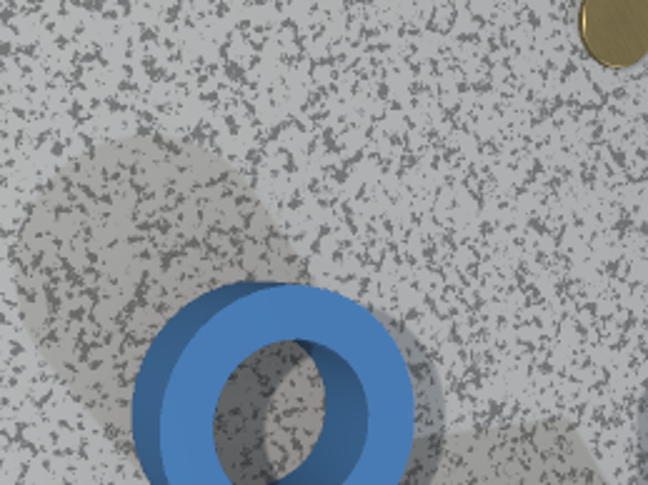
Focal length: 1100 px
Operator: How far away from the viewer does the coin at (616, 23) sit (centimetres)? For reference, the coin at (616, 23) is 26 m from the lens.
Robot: I think there's been a mix-up: it looks like 25.9 cm, not 26 m.
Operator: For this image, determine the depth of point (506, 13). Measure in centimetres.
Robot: Approximately 24.9 cm
